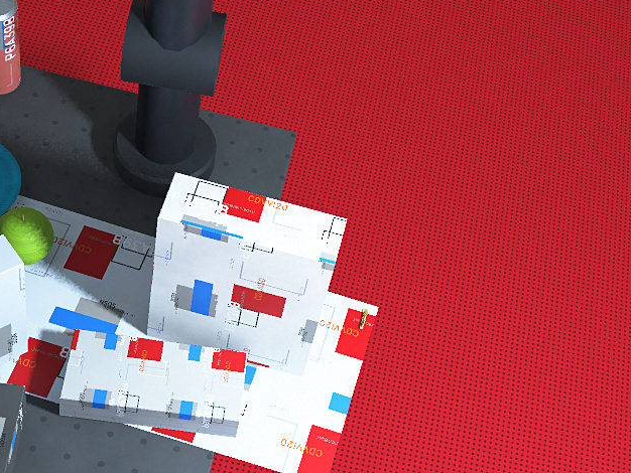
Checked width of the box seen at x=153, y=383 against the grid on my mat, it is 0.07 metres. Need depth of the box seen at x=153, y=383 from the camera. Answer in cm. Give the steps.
Actual span = 7.0 cm (given)
Edges: (147, 426), (158, 340)
Apparent span = √((158 - 147)² + (426 - 340)²) = 87 px
Focal length ≈ 1320 px
Distance = focal length × actual span / apparent span = 1320 × 7.0 / 87 = 106.2 cm
